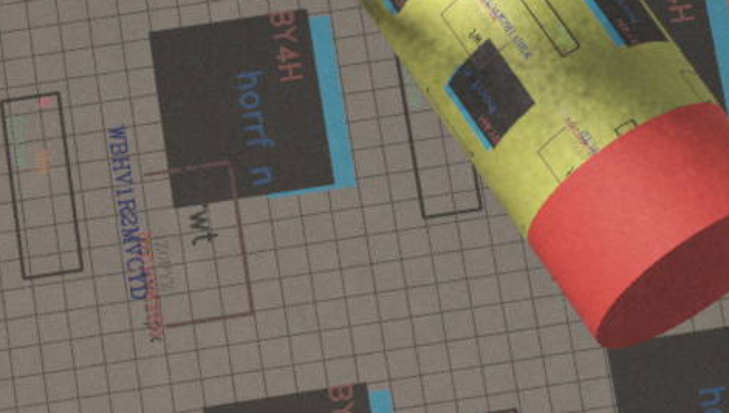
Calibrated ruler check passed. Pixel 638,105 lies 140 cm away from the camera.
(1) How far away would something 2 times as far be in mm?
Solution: It works out to 2800 millimeters.
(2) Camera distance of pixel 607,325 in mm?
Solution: 1410 millimeters from the camera.
